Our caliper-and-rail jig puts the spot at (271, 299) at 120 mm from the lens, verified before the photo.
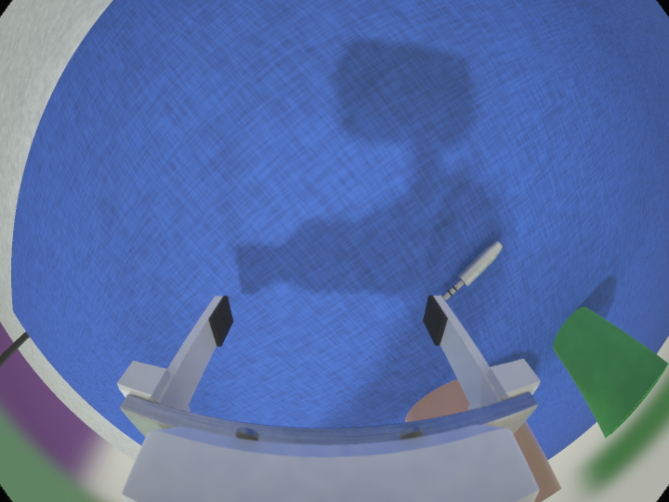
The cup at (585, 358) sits 104 mm from the camera.
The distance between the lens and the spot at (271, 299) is 120 mm.
